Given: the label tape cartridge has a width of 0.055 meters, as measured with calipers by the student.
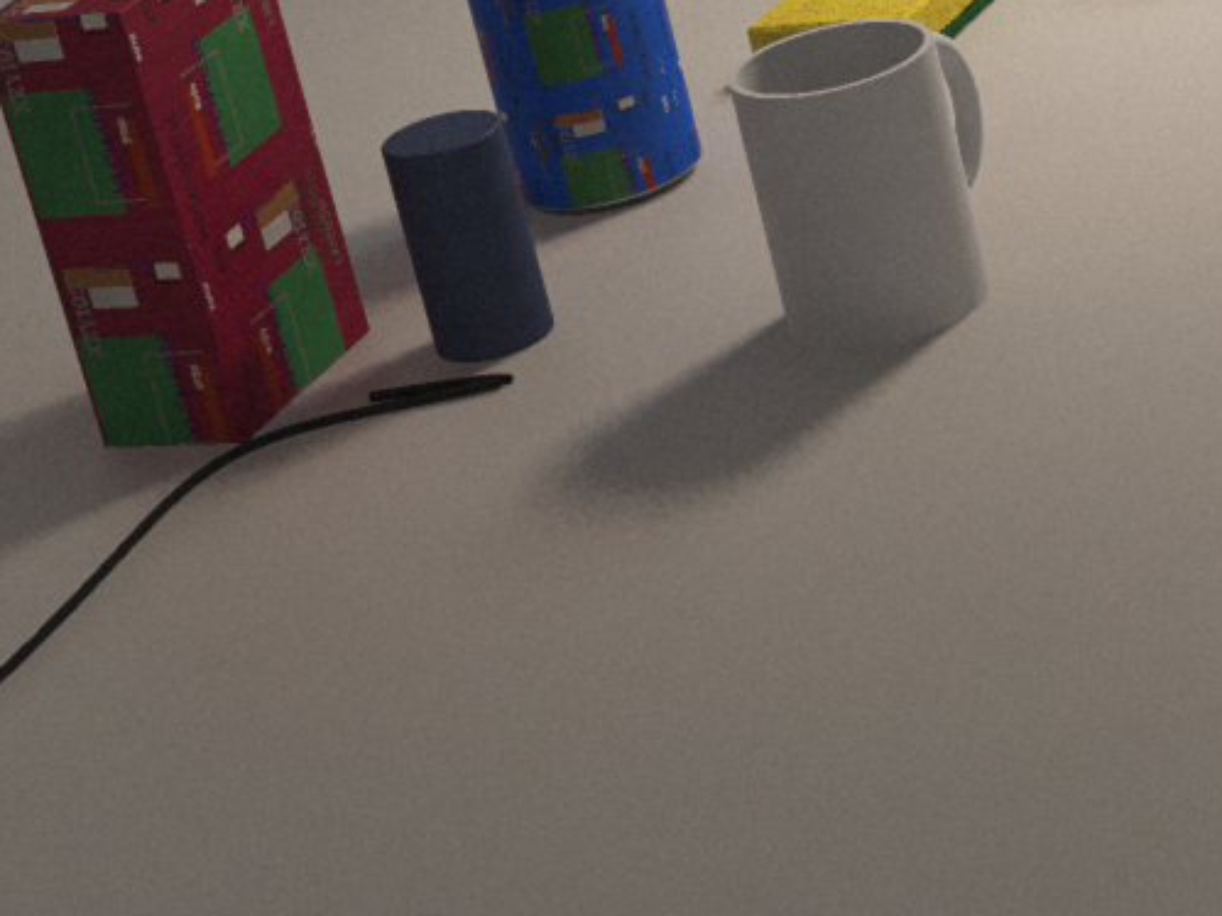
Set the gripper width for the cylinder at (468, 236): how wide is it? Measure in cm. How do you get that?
Distance from the camera: about 164.4 cm
Edge pixels: (410, 251), (526, 221)
Apparent span = sqrt((526 - 410)^2 + (251 - 221)^2) = 120 px
Focal length: about 4600 px
Real span = distance from the camera * apparent span / focal length = 164.4 * 120 / 4600 = 4.3 cm
